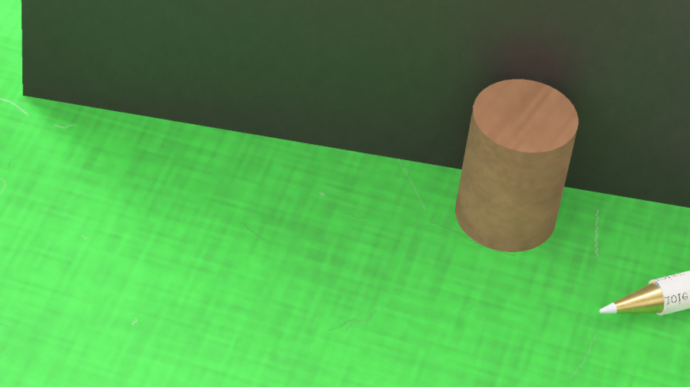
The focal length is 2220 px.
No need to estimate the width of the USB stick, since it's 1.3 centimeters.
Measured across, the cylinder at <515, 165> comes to 3.8 centimeters.
